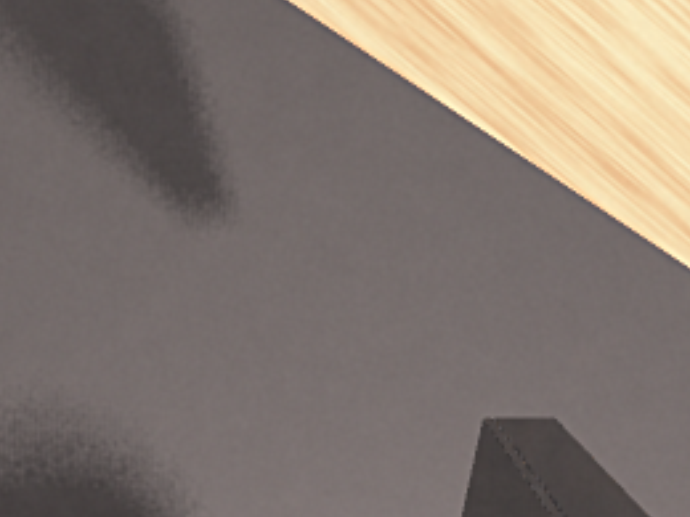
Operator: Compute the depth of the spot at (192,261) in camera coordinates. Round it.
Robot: 5 inches
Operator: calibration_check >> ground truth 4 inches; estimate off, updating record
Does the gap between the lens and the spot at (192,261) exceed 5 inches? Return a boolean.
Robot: False
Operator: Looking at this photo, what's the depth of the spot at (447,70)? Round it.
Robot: 5 inches
